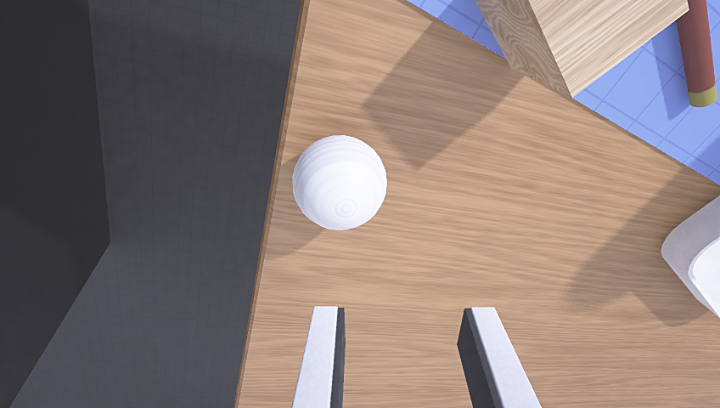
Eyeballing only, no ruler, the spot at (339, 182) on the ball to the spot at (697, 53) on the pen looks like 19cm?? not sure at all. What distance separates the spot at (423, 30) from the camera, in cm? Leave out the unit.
15.9
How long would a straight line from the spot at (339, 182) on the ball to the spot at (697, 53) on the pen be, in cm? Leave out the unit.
18.2
